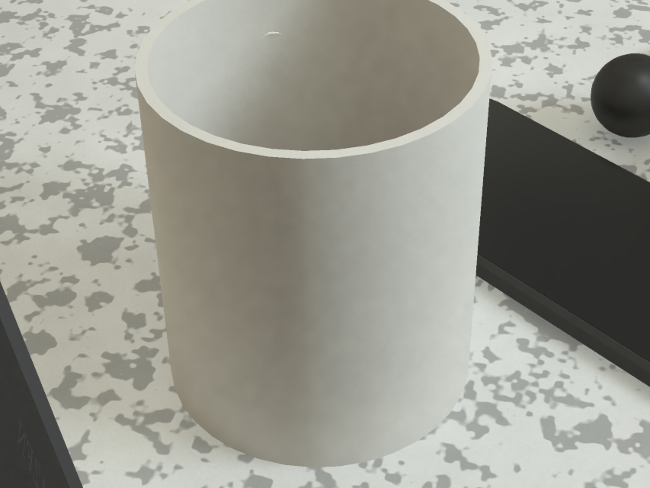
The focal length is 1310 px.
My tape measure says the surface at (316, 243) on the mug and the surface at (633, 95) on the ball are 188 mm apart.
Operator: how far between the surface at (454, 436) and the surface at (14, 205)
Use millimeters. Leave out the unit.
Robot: 176
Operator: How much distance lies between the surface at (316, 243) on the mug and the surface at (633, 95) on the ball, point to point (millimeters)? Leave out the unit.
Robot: 188
